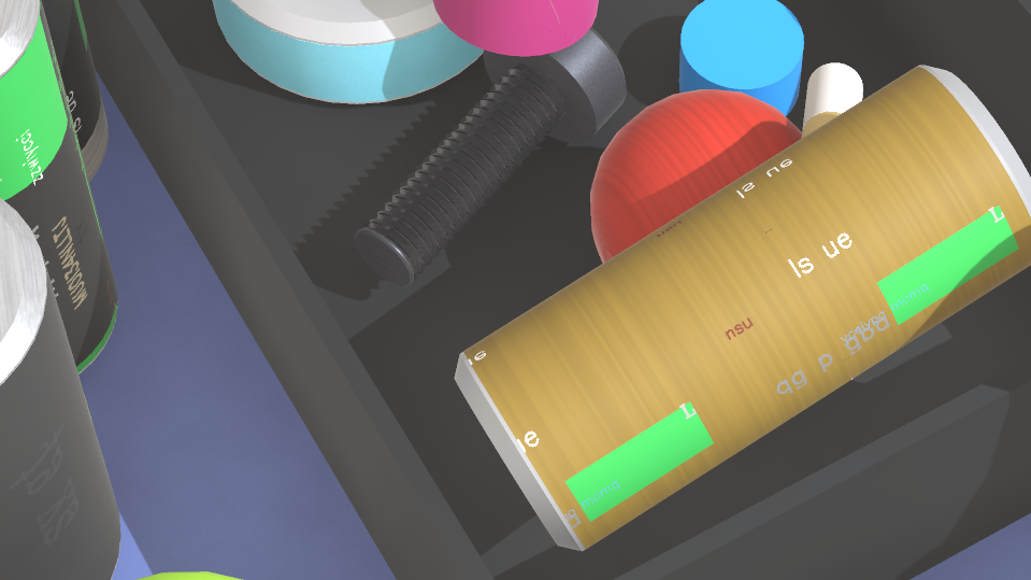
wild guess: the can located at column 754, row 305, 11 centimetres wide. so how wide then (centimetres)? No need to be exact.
5
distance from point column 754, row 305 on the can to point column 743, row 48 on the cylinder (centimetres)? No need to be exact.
15
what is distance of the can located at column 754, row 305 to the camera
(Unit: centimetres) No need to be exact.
62
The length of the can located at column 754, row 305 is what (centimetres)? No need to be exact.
13
